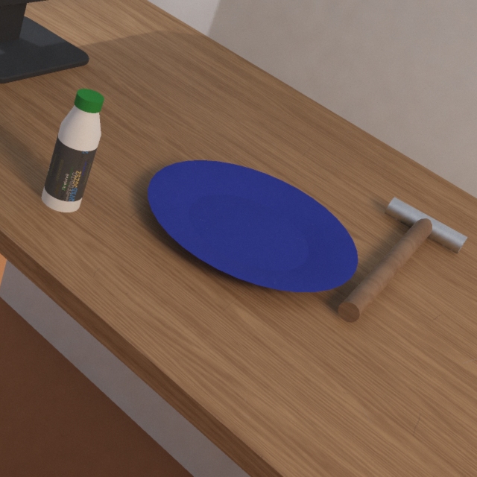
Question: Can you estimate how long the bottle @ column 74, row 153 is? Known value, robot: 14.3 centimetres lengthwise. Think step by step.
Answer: Actual size: about 14.3 cm (given)
So the length is 14.3 cm.
